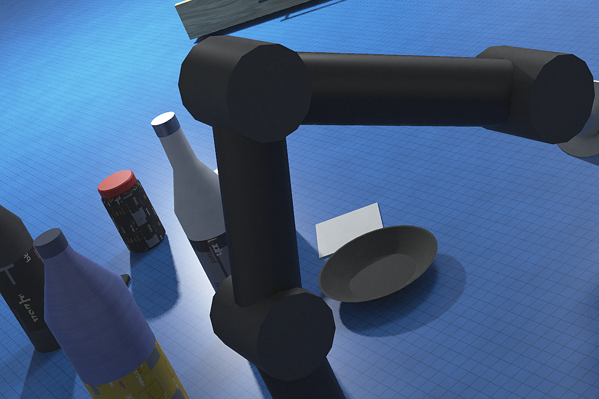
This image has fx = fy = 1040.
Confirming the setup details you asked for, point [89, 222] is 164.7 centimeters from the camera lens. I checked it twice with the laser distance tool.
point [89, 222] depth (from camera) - 164.7 centimeters.
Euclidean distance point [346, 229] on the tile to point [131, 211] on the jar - 32.3 centimeters.
